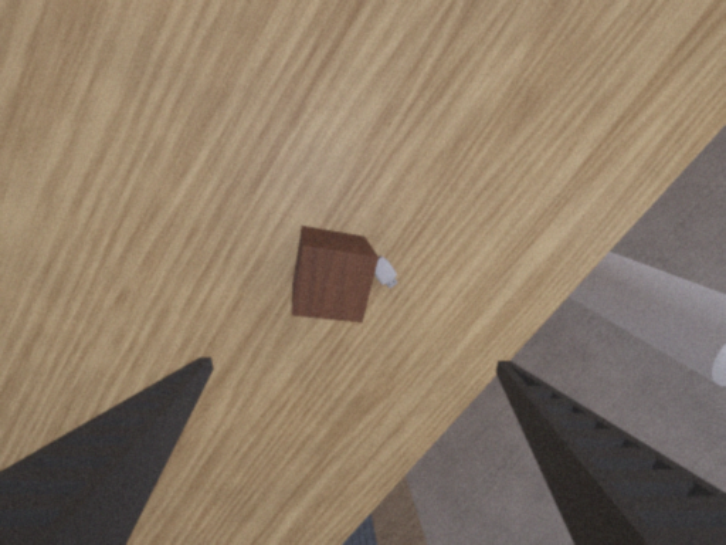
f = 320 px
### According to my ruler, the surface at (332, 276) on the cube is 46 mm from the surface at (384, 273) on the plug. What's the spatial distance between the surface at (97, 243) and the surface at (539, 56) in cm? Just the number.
24.1

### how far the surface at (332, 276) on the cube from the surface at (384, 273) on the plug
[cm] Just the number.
4.6

